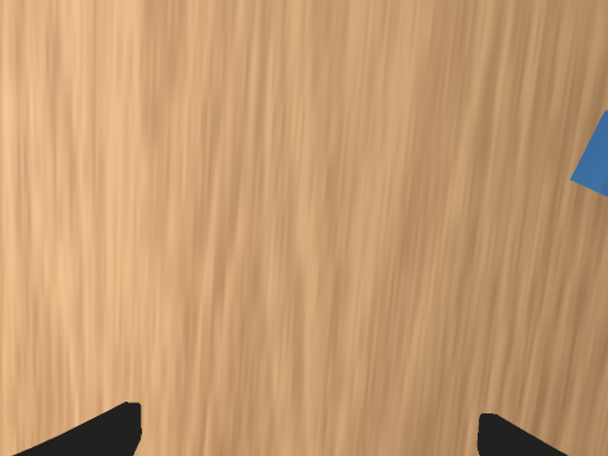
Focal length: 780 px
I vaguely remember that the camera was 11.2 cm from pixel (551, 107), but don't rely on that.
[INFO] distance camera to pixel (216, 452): 35.1 cm.
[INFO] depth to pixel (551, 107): 32 cm.
